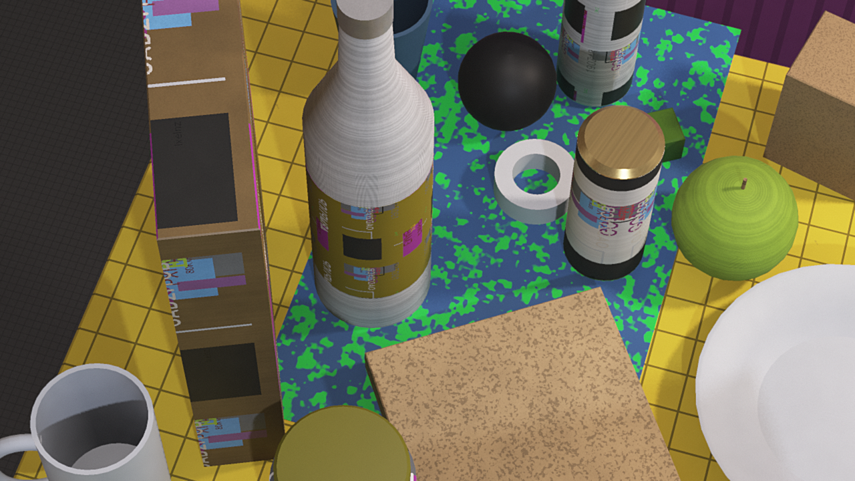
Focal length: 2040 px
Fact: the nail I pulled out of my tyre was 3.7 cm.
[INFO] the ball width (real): 6.5 cm.
